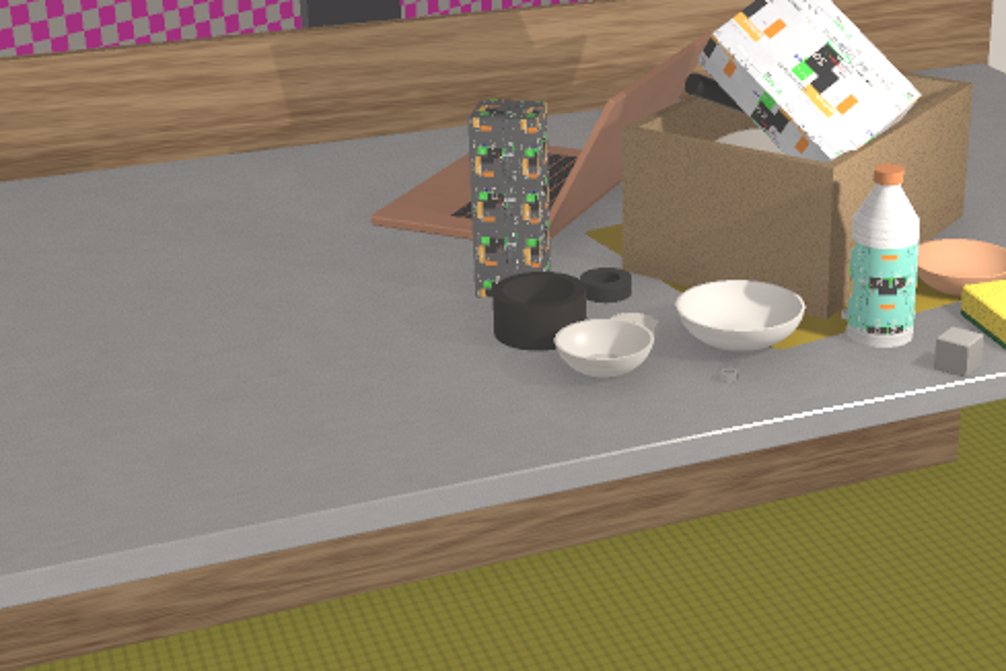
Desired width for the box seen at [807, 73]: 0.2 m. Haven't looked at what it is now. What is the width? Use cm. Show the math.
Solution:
Depth ≈ 181.9 cm
Opposite edges: (744, 11), (868, 140)
Apparent span = sqrt((868 - 744)^2 + (140 - 11)^2) = 179 px
Focal length ≈ 1690 px
True span = depth * apparent span / focal length = 181.9 * 179 / 1690 = 19.3 cm
